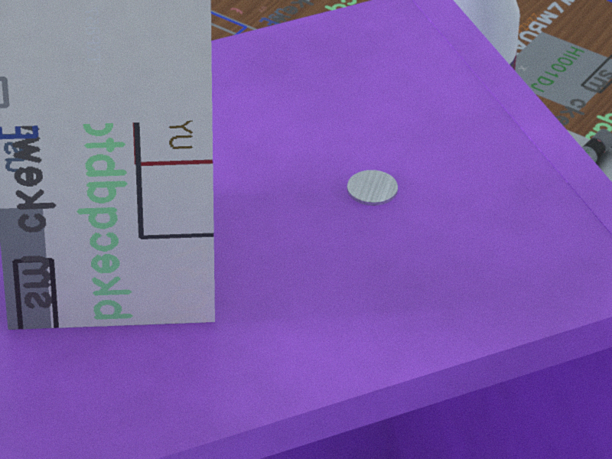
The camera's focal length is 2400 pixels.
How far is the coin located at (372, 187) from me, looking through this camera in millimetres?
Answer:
897mm from the camera.
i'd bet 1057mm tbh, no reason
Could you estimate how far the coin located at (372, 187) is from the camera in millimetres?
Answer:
About 897mm.
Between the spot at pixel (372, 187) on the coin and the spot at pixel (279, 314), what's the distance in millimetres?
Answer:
I'd say 77mm.
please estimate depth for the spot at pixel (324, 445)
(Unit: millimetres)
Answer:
About 1148mm from the camera.
